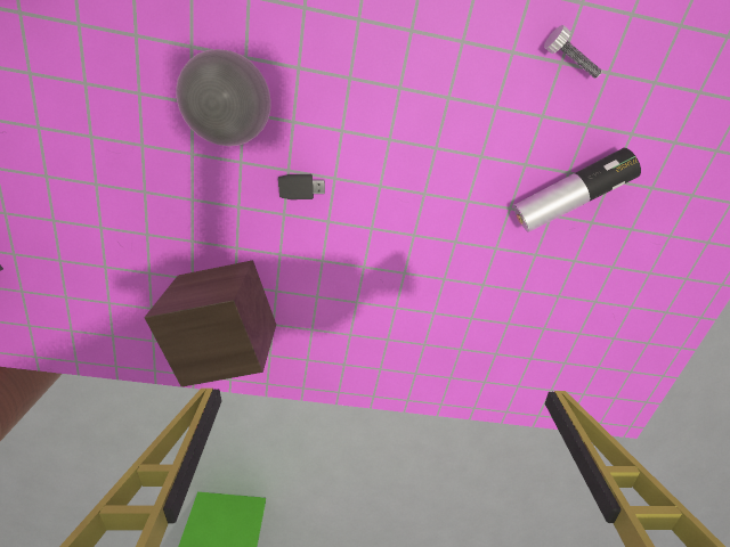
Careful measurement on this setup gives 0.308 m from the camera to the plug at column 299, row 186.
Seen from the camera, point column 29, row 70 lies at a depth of 0.275 m.
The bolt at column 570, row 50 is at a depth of 0.269 m.
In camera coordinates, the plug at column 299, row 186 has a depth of 0.308 m.
